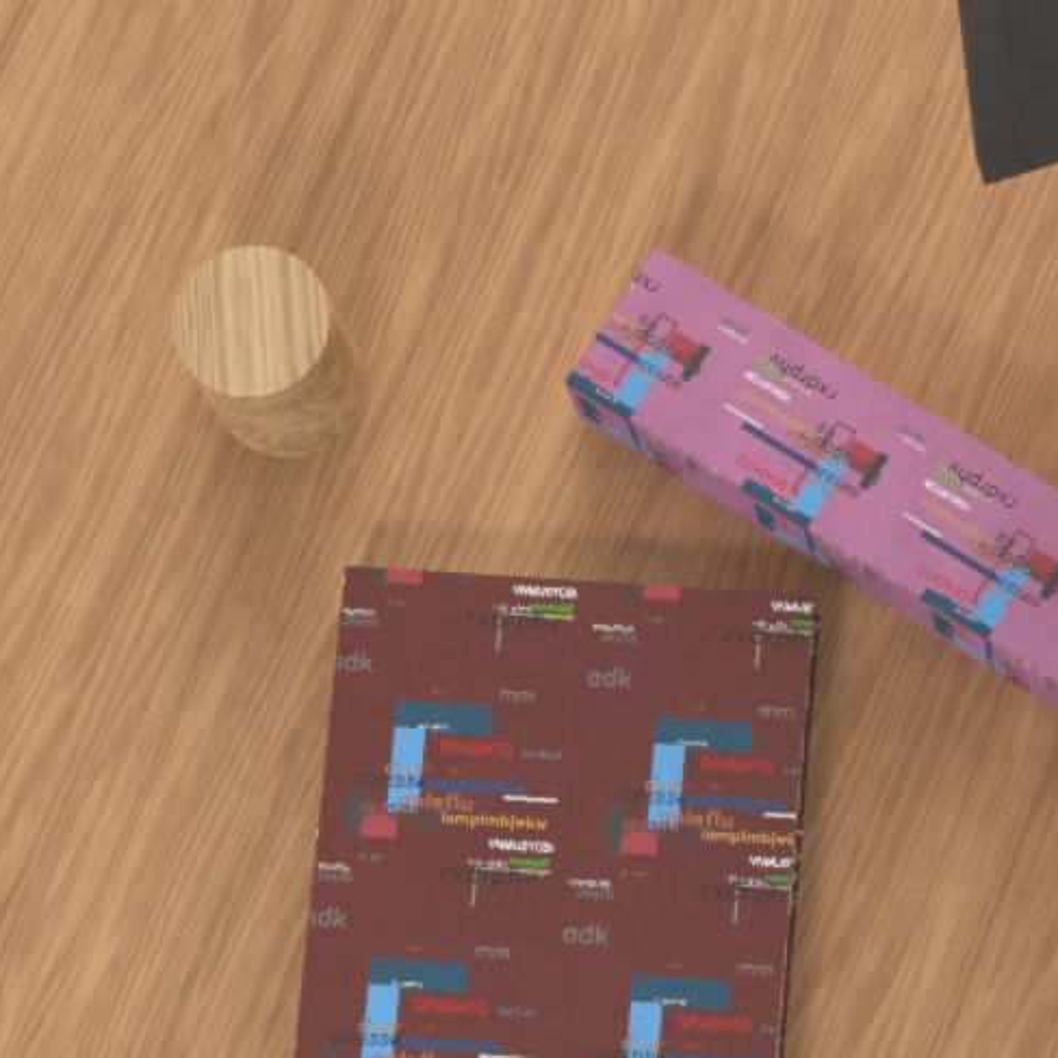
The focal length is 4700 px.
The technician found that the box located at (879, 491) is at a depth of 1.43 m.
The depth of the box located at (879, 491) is 1.43 m.
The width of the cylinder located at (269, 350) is 0.05 m.
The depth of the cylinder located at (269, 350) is 1.42 m.
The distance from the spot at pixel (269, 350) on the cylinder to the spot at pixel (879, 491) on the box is 0.19 m.
